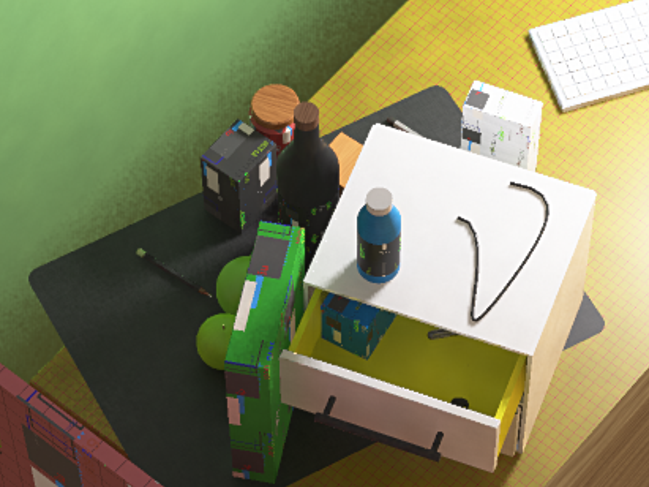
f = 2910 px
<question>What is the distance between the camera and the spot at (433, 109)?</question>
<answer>Roughly 3.77 m.</answer>
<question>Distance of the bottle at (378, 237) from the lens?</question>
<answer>Roughly 3.27 m.</answer>
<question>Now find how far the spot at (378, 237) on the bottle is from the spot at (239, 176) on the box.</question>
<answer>Around 0.36 m.</answer>
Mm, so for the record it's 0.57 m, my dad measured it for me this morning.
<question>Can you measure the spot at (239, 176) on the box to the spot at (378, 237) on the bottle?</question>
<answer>From what you told me, 0.57 m.</answer>
